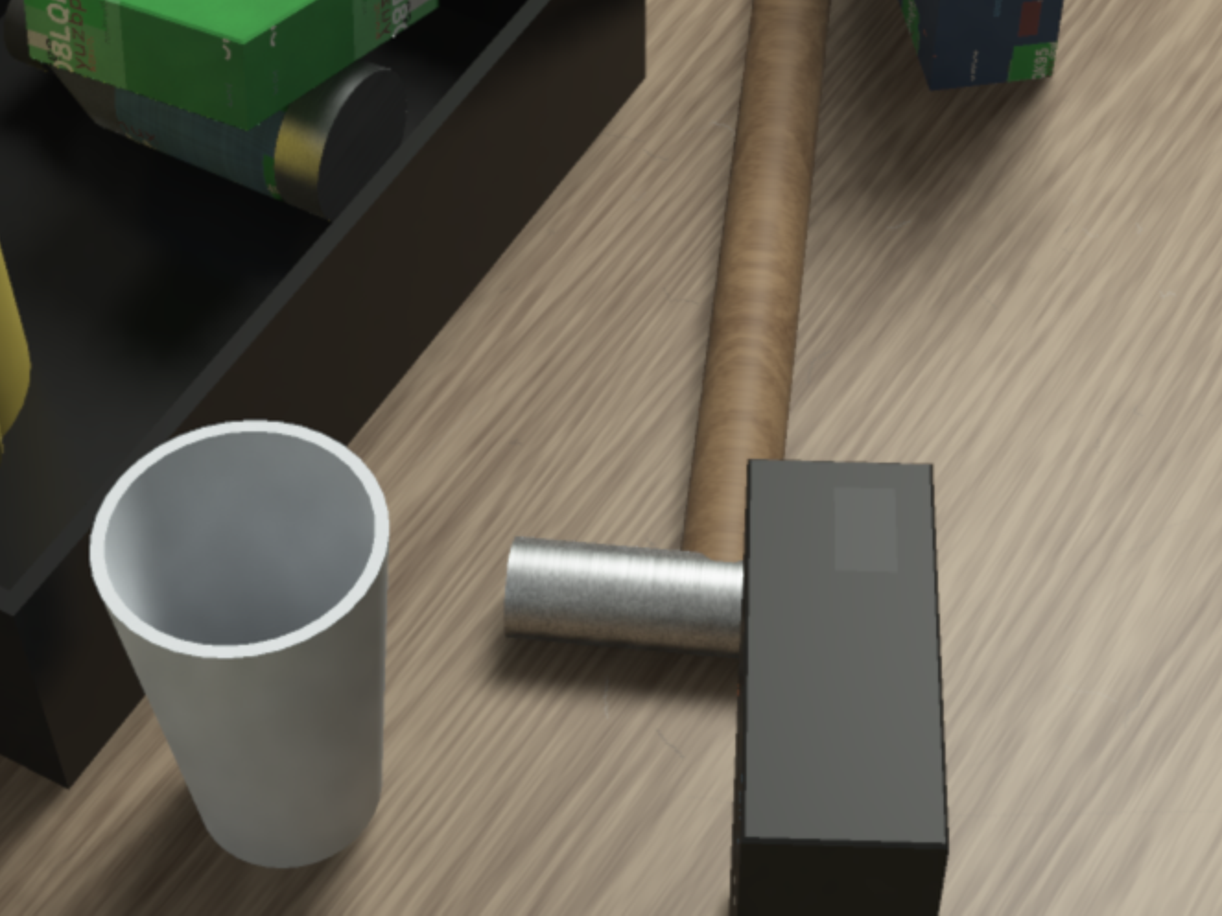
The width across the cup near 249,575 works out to 59 millimeters.
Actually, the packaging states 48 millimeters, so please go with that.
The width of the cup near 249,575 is 48 millimeters.
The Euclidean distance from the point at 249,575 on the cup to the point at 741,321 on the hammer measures 137 millimeters.
